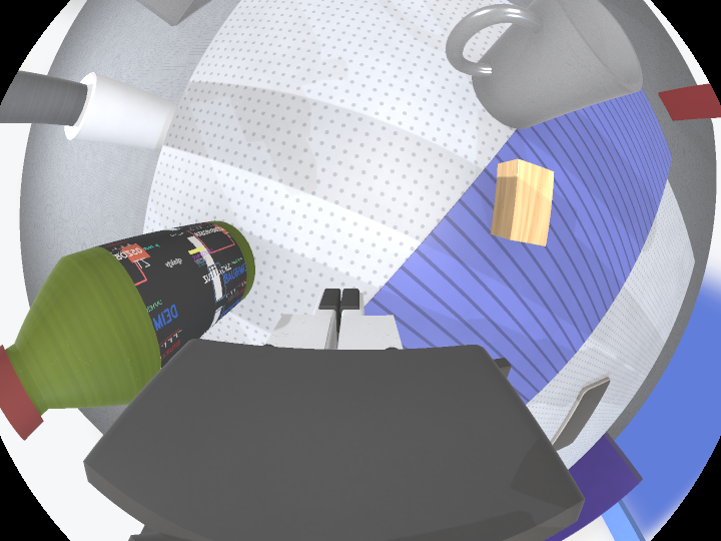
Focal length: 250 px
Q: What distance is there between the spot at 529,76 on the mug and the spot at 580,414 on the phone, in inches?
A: 16.5
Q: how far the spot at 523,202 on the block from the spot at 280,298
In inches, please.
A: 7.1
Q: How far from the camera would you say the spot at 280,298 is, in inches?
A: 7
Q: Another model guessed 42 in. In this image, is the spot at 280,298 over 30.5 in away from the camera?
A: Nope
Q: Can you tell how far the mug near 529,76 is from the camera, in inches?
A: 3.1
